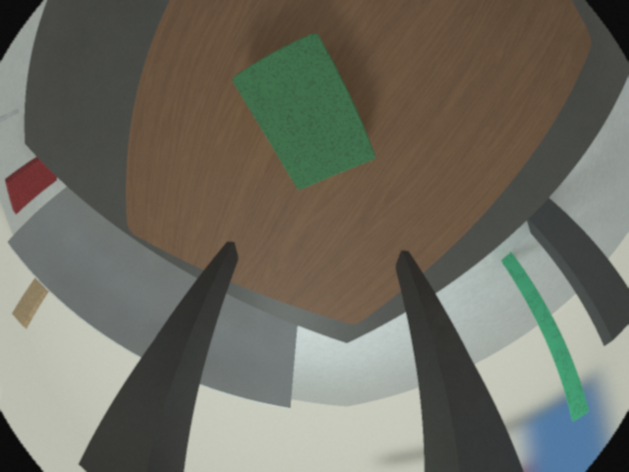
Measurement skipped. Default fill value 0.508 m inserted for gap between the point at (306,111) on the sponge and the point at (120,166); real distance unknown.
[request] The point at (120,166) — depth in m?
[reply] 0.196 m
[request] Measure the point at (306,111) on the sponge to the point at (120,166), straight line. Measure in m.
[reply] 0.245 m
